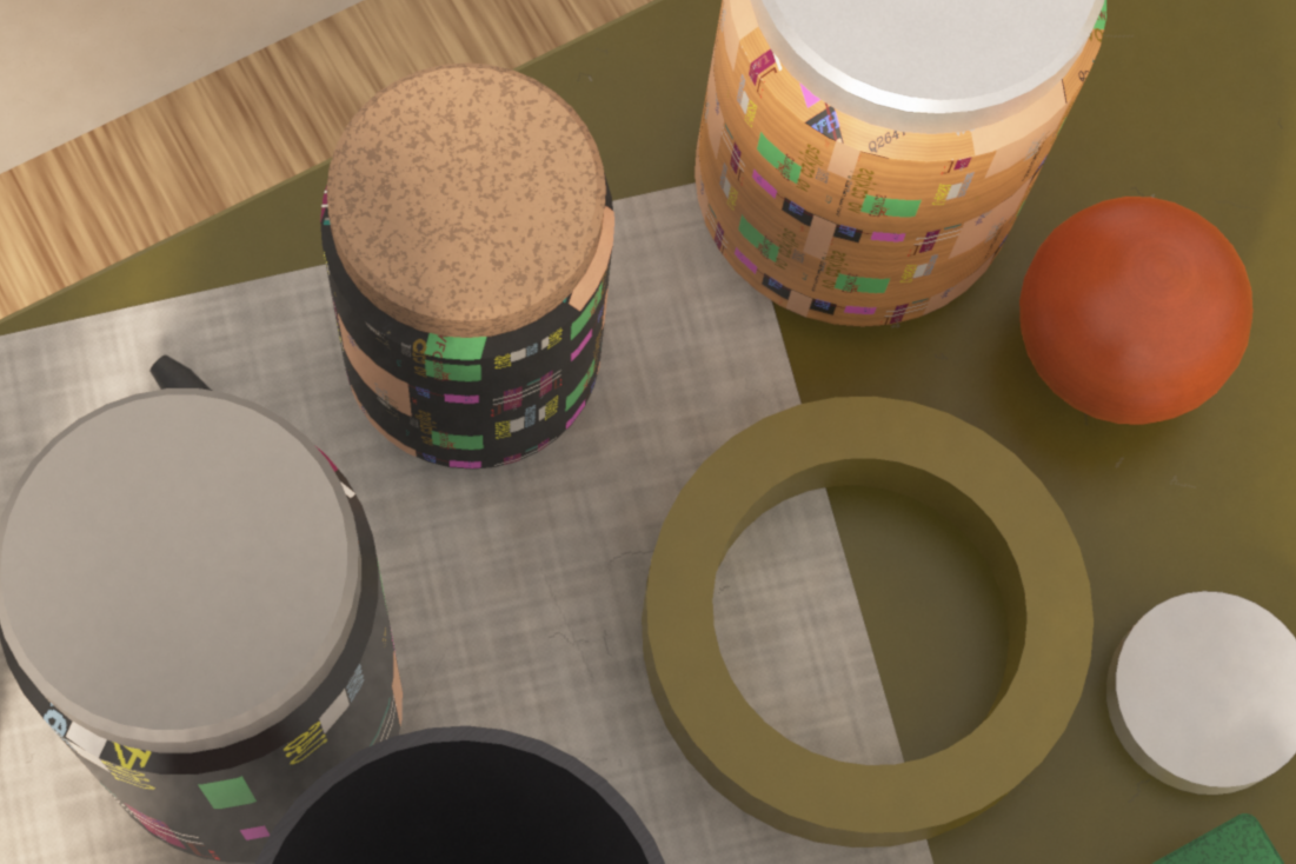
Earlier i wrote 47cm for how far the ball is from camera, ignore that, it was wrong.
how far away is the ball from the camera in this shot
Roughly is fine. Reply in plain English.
I'd estimate 61cm.
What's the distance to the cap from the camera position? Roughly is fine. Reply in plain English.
Close to 63cm.
